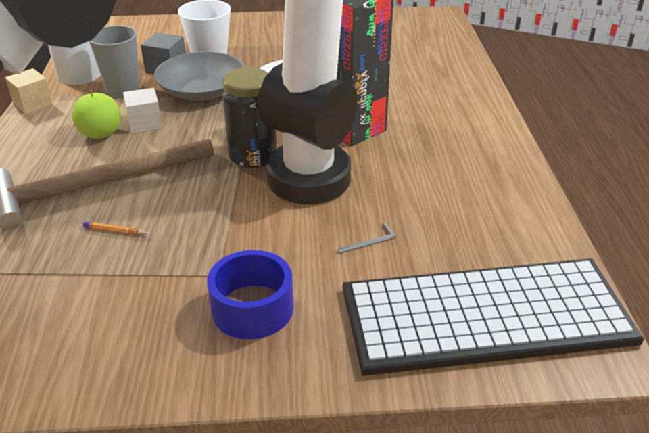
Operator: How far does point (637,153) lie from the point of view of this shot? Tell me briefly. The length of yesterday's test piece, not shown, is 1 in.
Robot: The depth at point (637,153) is 103.6 in.
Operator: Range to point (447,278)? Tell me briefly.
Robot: Point (447,278) sits 32.8 in from the camera.
